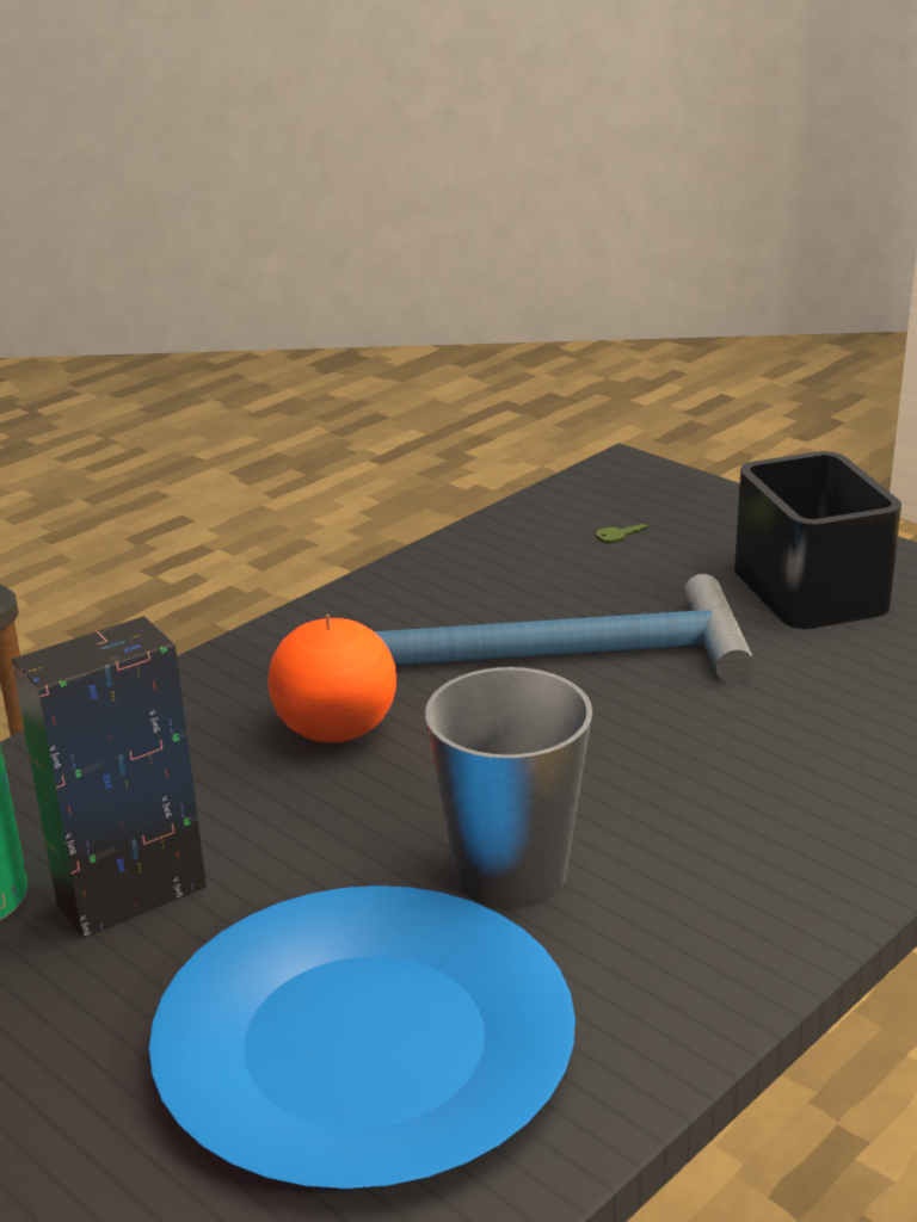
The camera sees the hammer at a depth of 116 centimetres.
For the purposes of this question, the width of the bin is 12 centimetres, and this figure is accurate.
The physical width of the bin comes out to 12 centimetres.
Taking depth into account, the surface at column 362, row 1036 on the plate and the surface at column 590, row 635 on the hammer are 39 centimetres apart.
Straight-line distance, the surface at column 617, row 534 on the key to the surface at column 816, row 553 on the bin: 20 centimetres.
